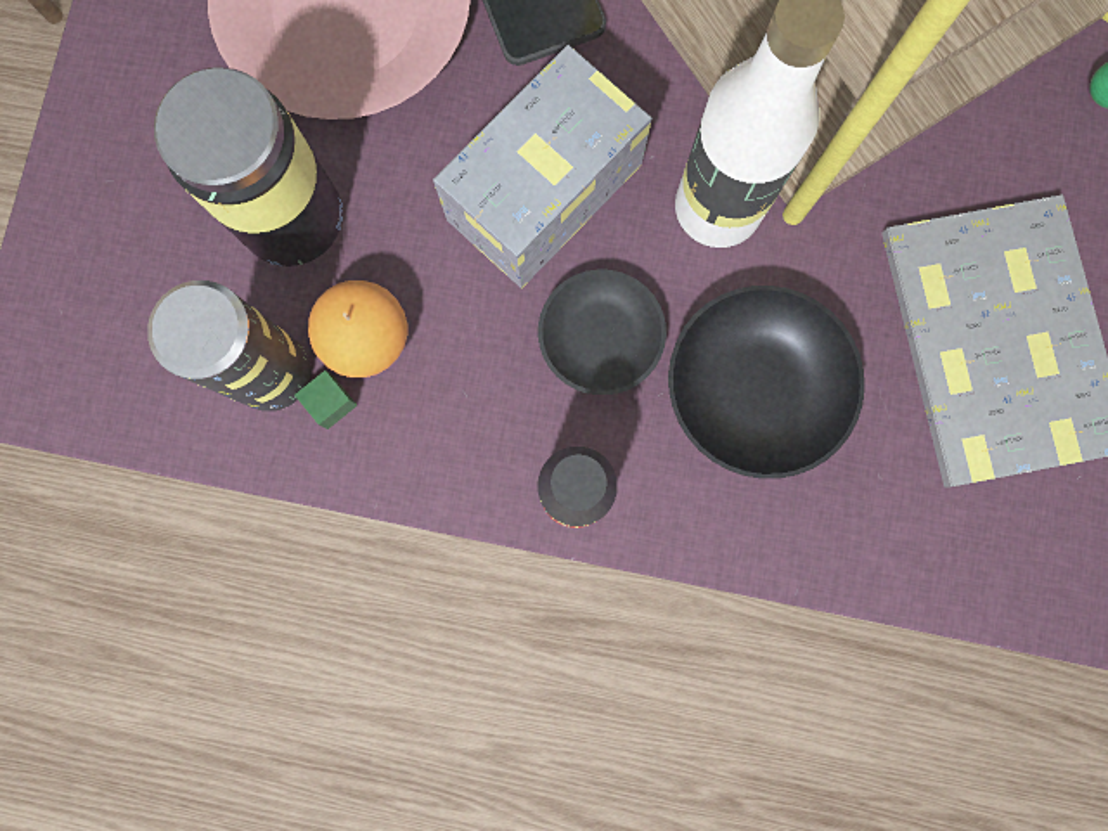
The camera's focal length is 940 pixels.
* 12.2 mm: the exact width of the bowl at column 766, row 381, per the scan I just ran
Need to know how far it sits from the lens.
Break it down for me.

12.2 mm can't be right, so I'll go by the picture.
True span ≈ 12.2 cm
Edge pixels: (669, 382), (863, 382)
Span in pixels = 863 - 669 = 194 px
Depth = focal length · true span / span in pixels = 940 · 12.2 / 194 = 59.1 cm
